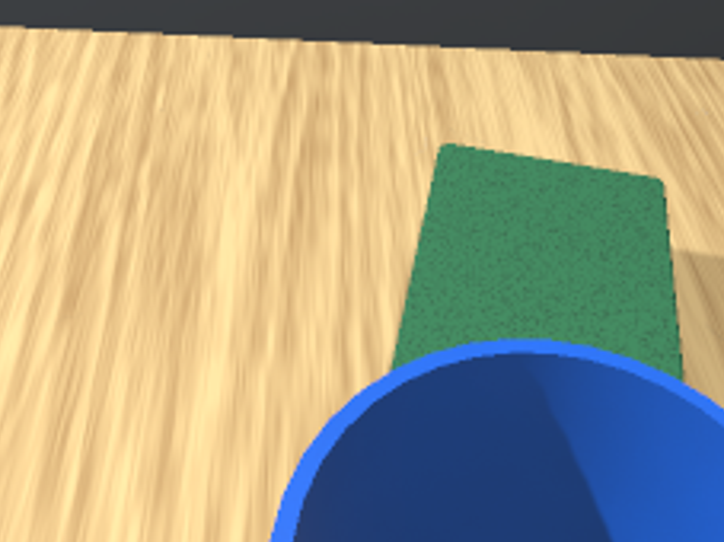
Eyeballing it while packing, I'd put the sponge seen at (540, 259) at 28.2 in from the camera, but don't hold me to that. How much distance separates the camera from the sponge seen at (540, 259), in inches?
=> 10.6
